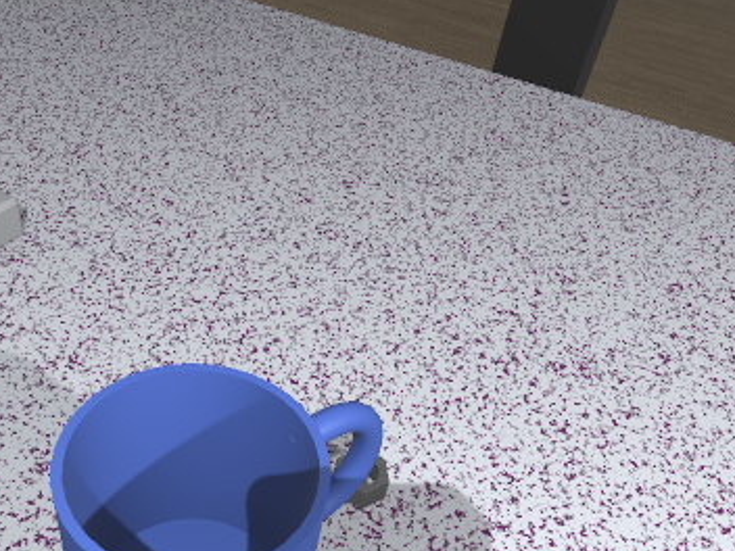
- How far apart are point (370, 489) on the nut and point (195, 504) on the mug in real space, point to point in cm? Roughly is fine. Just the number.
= 7
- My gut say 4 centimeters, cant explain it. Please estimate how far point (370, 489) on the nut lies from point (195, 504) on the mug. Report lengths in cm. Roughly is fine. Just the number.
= 7
